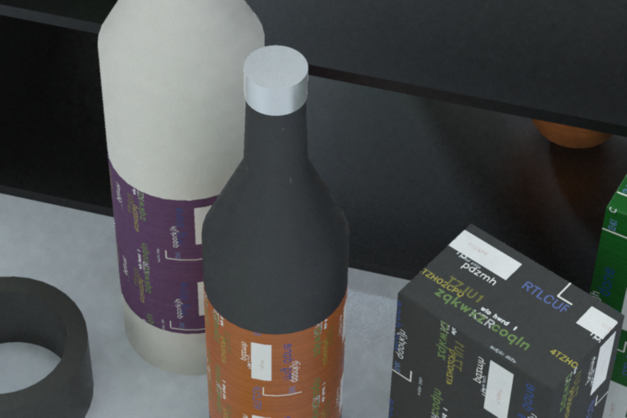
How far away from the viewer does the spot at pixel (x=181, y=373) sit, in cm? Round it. about 111 centimeters
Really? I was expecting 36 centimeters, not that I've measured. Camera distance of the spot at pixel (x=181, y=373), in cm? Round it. about 111 centimeters
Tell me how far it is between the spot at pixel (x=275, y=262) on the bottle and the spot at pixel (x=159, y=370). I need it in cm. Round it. about 23 centimeters
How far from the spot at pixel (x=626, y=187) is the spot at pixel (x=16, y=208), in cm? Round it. about 43 centimeters
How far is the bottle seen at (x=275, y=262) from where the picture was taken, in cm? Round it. about 91 centimeters
